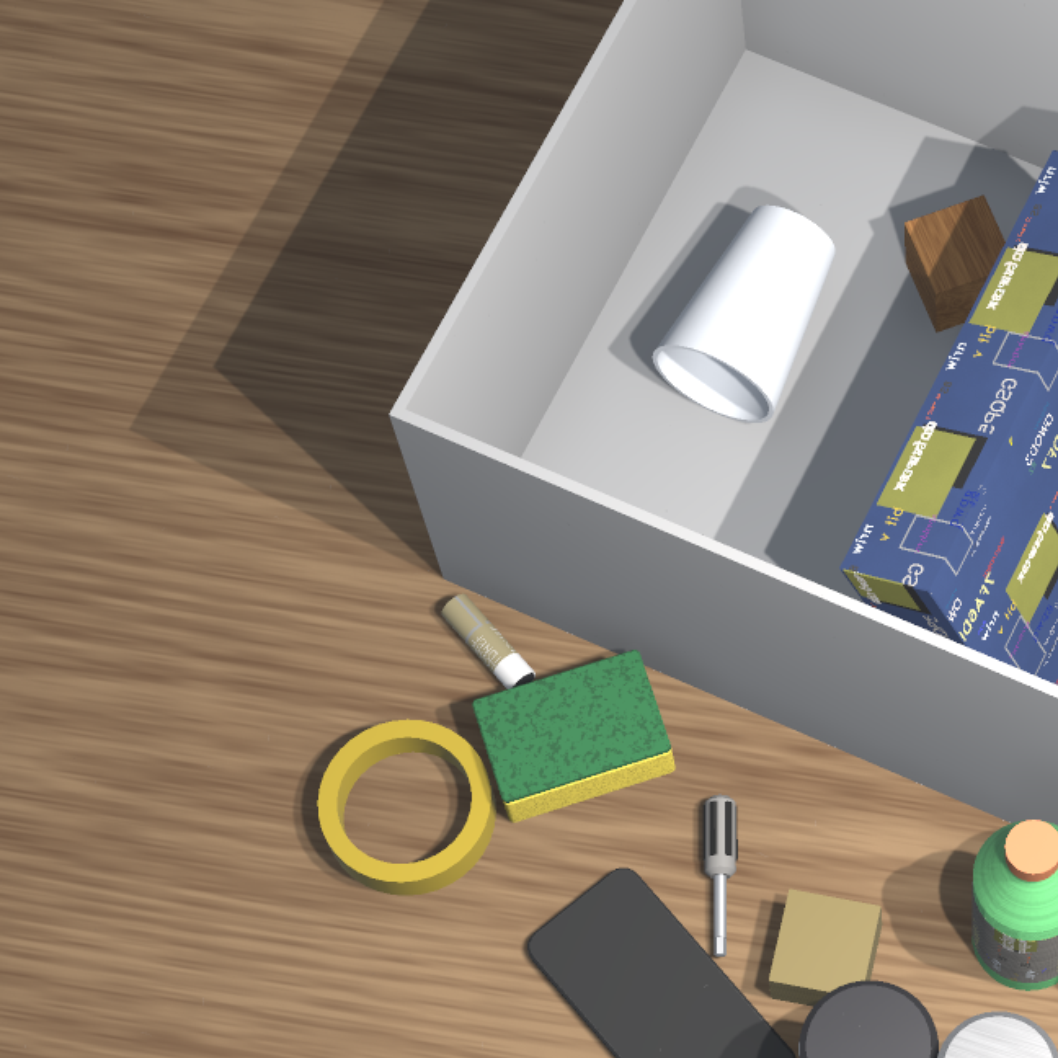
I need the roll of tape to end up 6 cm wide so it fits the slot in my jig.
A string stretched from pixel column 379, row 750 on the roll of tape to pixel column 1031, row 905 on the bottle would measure 41 cm.
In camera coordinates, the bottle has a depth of 193 cm.
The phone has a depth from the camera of 203 cm.
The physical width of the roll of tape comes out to 10 cm.
